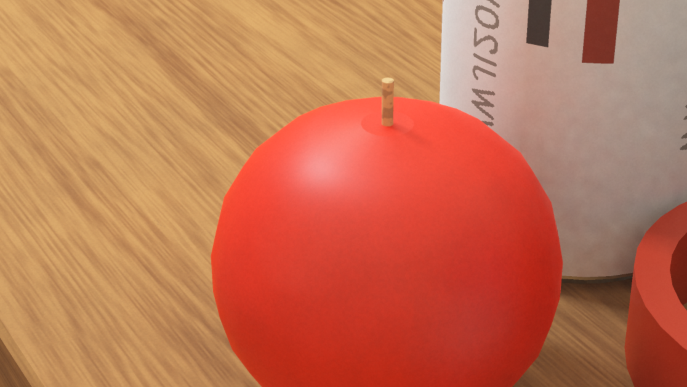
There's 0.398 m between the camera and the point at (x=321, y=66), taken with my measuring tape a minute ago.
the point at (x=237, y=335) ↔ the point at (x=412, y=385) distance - 0.032 m
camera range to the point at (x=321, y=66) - 0.398 m
